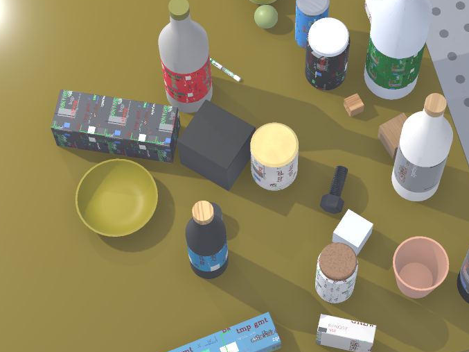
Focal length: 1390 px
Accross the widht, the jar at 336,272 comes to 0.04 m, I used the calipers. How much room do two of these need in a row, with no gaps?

0.08 m

